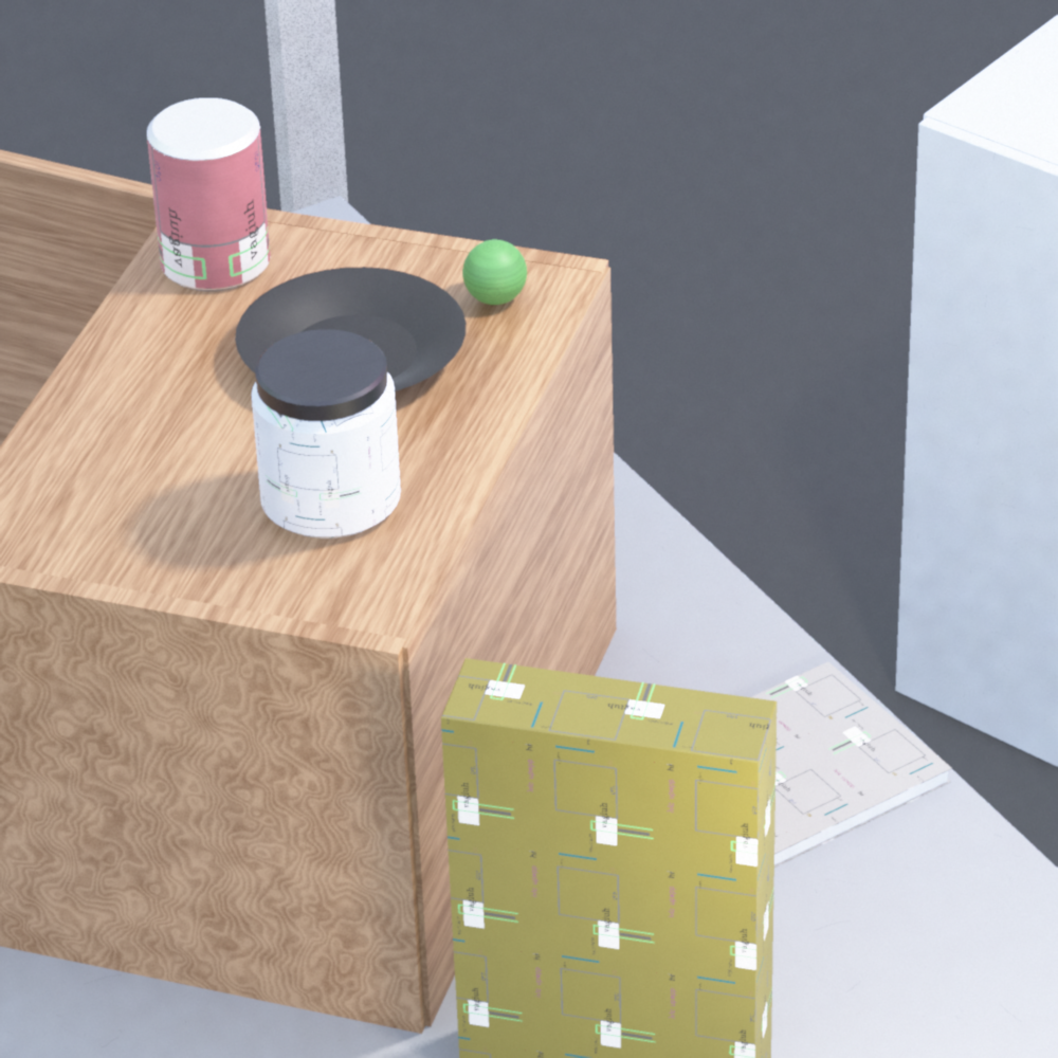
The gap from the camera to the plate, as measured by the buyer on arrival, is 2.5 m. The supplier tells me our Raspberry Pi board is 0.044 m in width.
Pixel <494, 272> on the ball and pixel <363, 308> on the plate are 0.1 m apart.
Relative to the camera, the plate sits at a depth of 2.5 m.
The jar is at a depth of 2.3 m.
